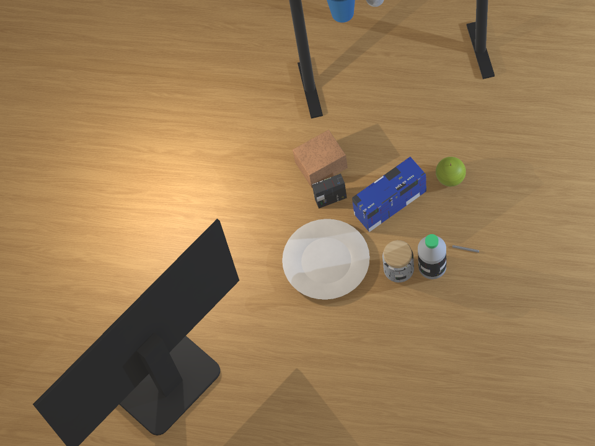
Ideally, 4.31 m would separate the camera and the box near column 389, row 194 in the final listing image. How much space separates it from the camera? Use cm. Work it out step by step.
True size: about 18.8 cm
Edges: (357, 217), (422, 170)
Size in the image = sqrt((422 - 357)^2 + (217 - 170)^2) = 80 px
Focal length: about 1530 px
Depth = focal length * true size / size in the image = 1530 * 18.8 / 80 = 359.6 cm
